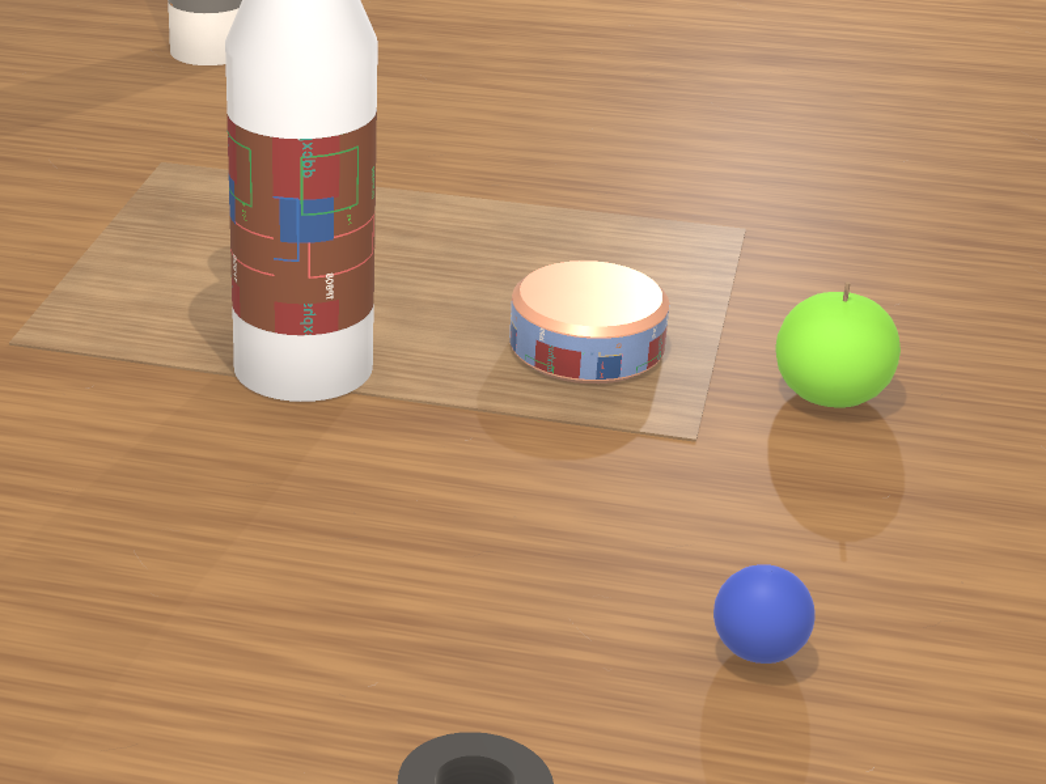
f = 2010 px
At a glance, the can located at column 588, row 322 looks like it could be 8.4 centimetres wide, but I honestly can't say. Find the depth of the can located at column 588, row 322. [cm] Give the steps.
Actual size ≈ 8.3 cm
Opposite edges: (510, 317), (667, 326)
Size in the image = sqrt((667 - 510)^2 + (326 - 317)^2) = 157 px
Depth = focal length * actual size / size in the image = 2010 * 8.3 / 157 = 106.3 cm
